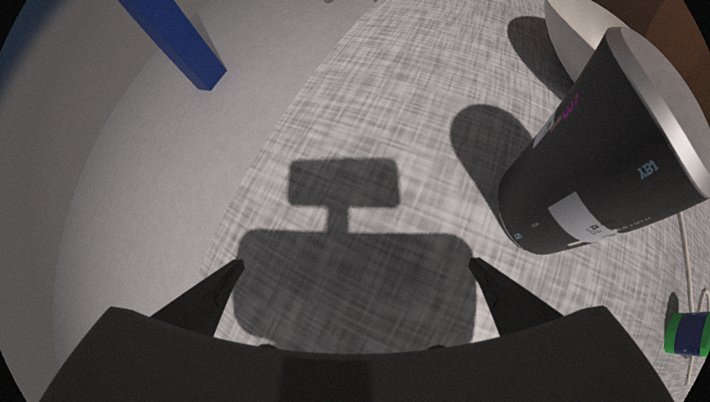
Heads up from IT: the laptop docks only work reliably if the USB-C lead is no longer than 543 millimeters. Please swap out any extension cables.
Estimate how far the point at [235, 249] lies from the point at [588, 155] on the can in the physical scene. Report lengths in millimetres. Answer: 201 millimeters
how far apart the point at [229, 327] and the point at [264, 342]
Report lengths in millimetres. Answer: 31 millimeters
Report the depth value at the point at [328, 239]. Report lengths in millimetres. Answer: 148 millimeters
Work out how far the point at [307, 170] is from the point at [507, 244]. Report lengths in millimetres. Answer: 143 millimeters
